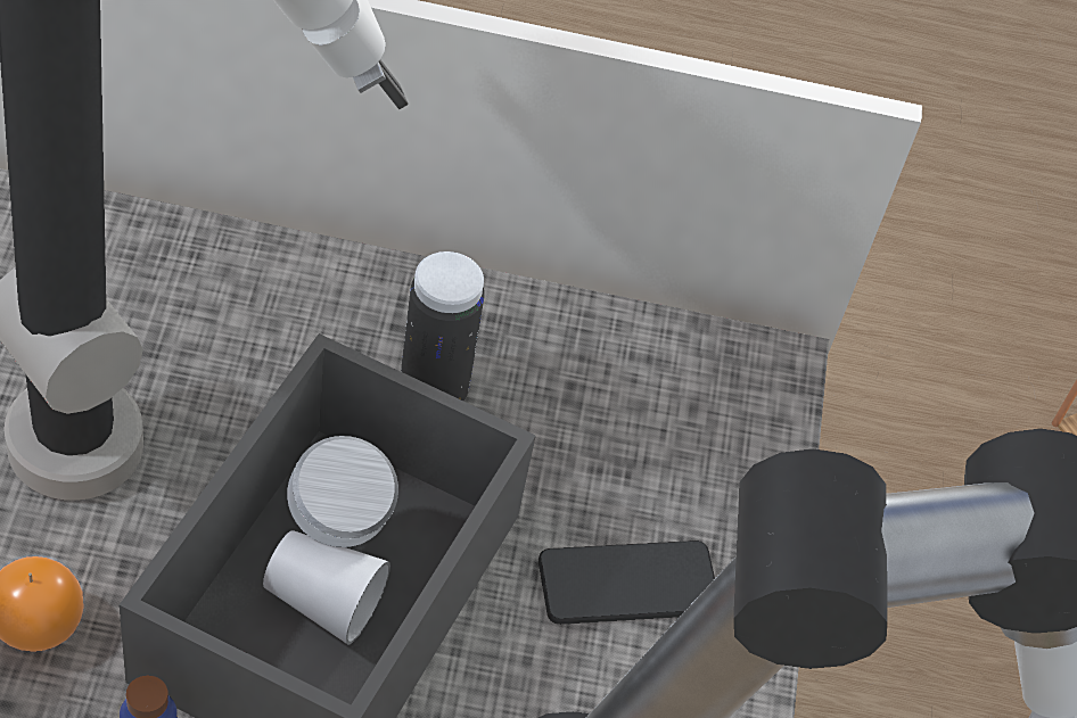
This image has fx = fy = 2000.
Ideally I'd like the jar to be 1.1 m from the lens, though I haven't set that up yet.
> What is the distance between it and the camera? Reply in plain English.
Maybe 1.65 m.
